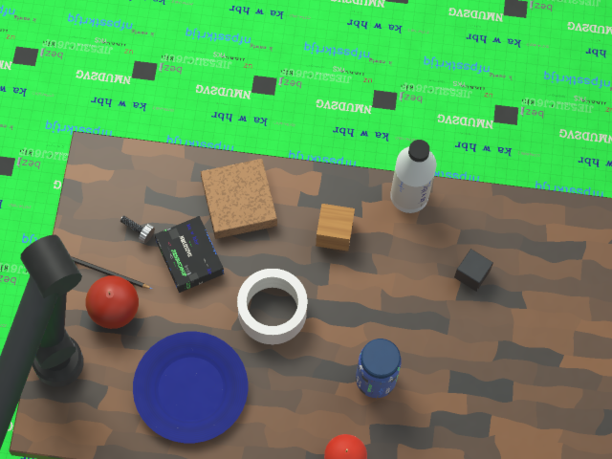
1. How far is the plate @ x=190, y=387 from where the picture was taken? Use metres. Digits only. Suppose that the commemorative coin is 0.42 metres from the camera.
2.24
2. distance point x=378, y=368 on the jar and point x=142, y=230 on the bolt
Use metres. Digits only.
0.43
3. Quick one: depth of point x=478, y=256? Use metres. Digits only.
2.29
